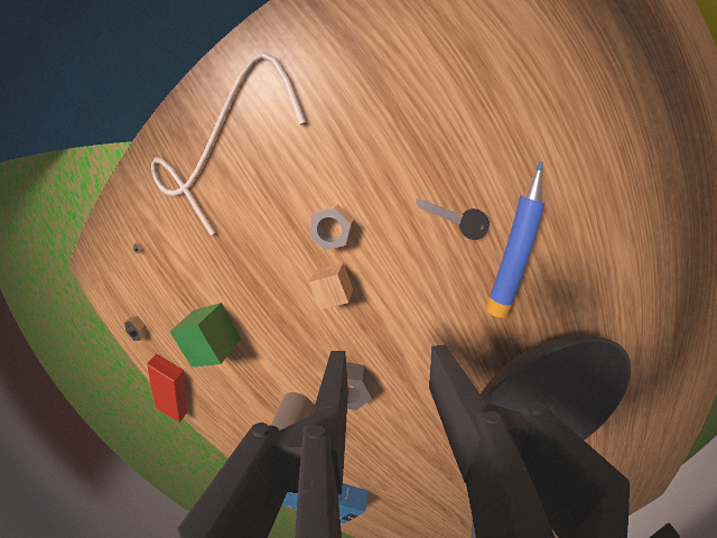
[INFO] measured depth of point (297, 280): 22.1 centimeters.
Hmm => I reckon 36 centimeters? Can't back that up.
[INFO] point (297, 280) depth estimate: 22.1 centimeters.
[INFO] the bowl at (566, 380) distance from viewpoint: 22.3 centimeters.
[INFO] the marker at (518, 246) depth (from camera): 17.2 centimeters.
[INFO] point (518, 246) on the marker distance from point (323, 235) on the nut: 13.1 centimeters.
